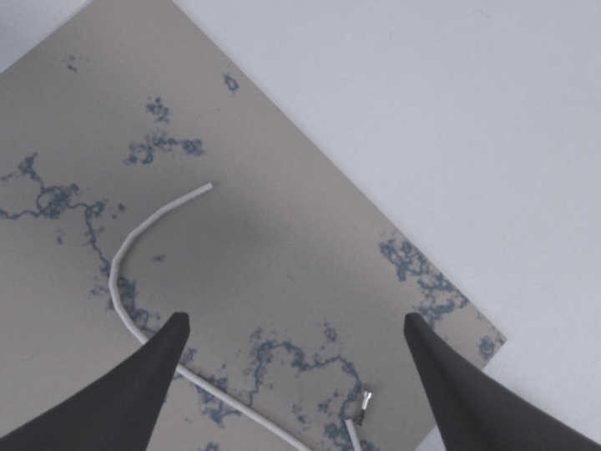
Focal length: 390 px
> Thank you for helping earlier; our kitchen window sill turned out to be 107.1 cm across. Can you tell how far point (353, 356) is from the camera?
About 20.1 cm
